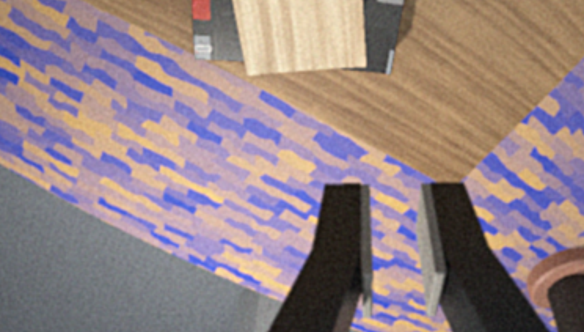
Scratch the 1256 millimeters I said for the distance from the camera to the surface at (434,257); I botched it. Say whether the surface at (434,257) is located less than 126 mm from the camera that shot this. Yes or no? yes
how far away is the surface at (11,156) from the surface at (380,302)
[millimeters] around 422 mm
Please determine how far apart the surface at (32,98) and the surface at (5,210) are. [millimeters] around 1555 mm
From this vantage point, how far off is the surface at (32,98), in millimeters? around 350 mm
